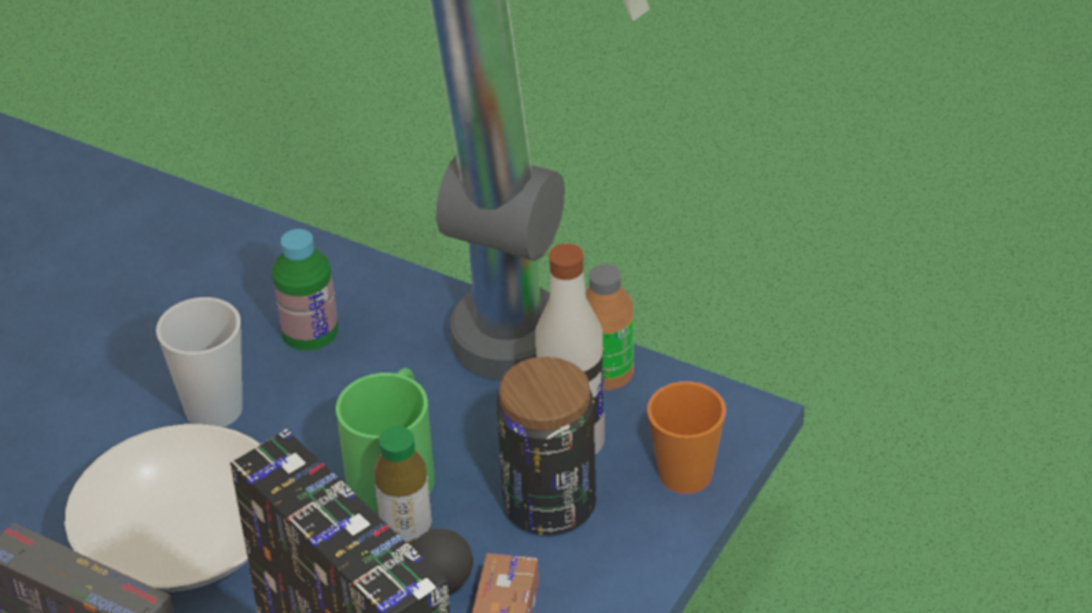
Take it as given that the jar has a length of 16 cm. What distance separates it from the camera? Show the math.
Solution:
True span ≈ 16.0 cm (from the question)
Edges: (543, 357), (550, 533)
Apparent span = √((550 - 543)² + (533 - 357)²) = 176 px
Focal length ≈ 2140 px
Distance from the camera = focal length × true span / apparent span = 2140 × 16.0 / 176 = 194.5 cm
